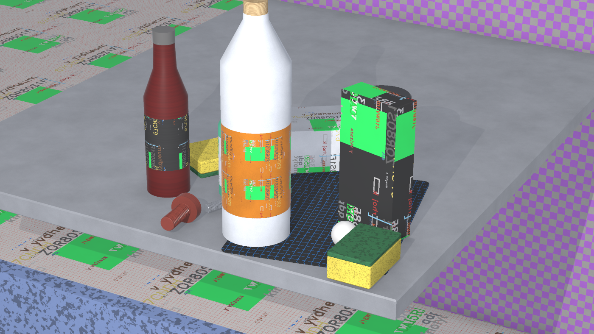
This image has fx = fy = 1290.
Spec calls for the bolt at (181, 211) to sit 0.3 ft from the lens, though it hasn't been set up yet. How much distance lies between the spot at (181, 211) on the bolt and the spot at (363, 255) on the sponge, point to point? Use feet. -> 0.9
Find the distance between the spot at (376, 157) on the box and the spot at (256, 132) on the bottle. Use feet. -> 0.5
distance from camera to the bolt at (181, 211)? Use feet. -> 5.5
